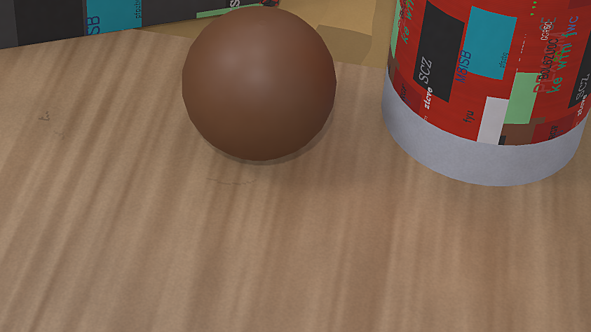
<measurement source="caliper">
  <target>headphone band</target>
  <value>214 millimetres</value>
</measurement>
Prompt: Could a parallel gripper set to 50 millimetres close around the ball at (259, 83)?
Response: yes

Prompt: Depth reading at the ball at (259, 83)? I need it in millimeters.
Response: 283

